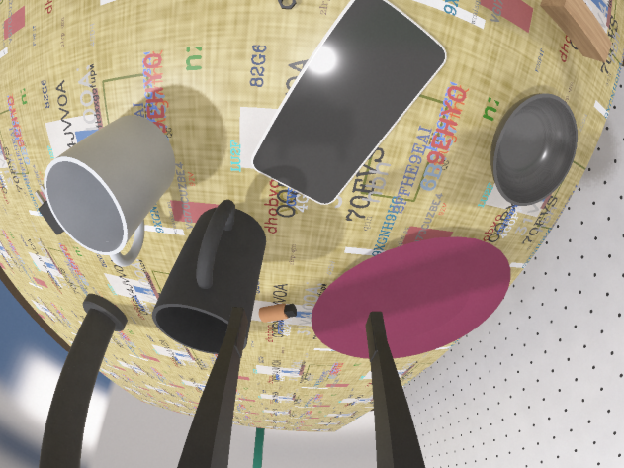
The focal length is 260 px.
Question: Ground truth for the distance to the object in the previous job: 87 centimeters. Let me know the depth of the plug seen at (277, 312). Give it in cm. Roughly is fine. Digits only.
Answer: 29

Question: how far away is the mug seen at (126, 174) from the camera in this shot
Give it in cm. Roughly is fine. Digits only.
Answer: 13

